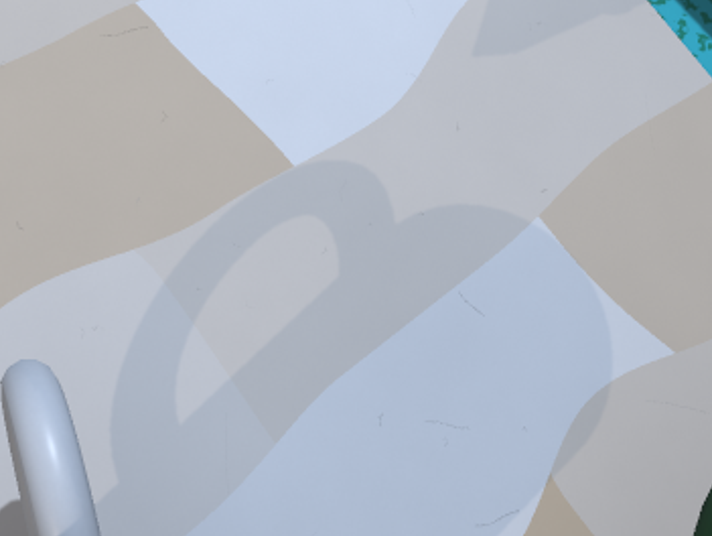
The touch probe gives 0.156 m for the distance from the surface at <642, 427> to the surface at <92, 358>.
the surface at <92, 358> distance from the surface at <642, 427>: 0.156 m
